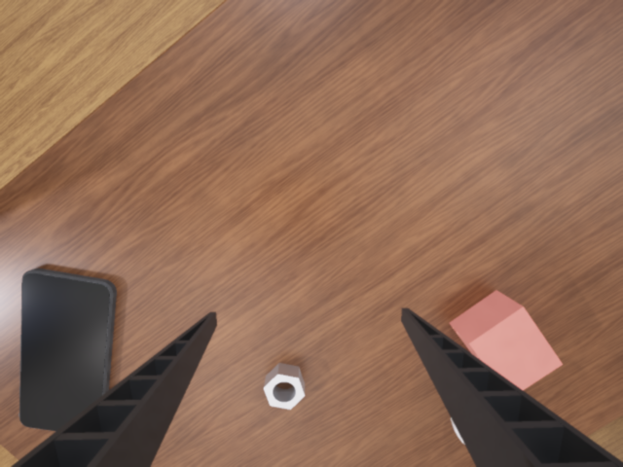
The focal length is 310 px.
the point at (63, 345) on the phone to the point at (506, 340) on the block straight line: 37.2 centimeters.
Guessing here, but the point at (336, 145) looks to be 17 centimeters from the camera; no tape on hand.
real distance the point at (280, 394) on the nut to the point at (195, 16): 89.3 centimeters.
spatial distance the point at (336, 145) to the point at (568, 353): 29.3 centimeters.
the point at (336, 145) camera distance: 25.2 centimeters.
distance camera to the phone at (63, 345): 27.1 centimeters.
